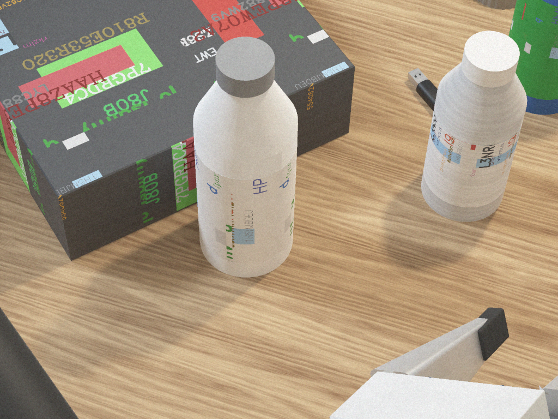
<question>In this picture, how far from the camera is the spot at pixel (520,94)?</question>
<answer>around 28.5in</answer>
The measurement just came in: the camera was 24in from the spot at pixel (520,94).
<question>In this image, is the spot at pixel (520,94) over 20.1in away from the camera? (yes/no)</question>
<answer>yes</answer>
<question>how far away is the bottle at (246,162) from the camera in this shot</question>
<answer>around 22.4in</answer>
